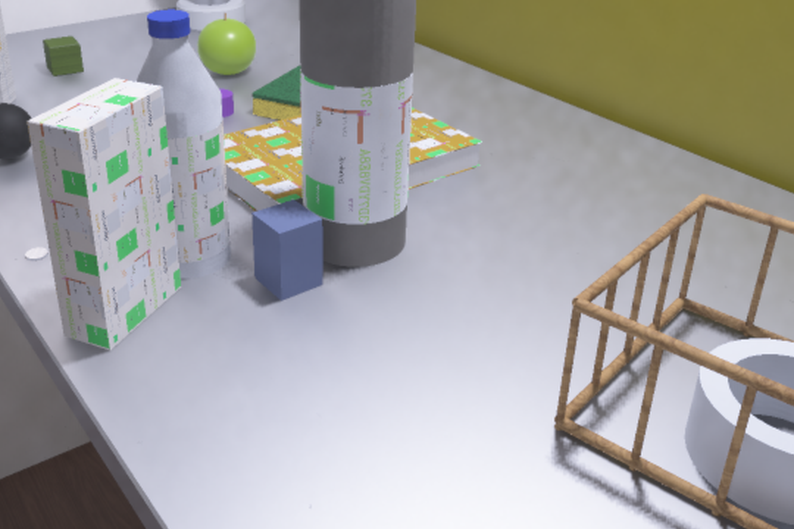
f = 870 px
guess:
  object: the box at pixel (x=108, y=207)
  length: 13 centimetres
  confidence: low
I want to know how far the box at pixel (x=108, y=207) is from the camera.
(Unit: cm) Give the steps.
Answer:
Physical size ≈ 17.7 cm
Edge pixels: (93, 89), (117, 342)
Apparent size = √((117 − 93)² + (342 − 89)²) = 254 px
Depth = focal length × physical size / apparent size = 870 × 17.7 / 254 = 60.6 cm
